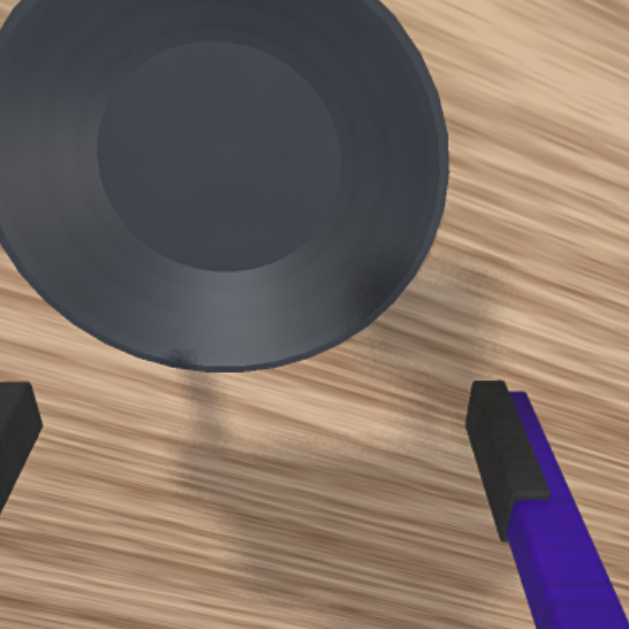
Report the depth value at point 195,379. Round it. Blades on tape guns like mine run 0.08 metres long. 0.27 metres
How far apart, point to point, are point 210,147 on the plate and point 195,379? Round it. 0.11 metres
